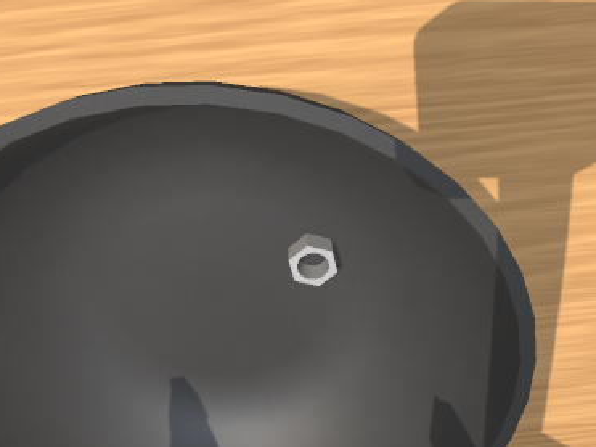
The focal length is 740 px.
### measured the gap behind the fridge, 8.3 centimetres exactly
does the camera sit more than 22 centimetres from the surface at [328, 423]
No.

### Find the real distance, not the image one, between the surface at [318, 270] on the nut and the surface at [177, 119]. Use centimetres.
4.9 centimetres.

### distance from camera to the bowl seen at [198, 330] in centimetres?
17.7 centimetres.

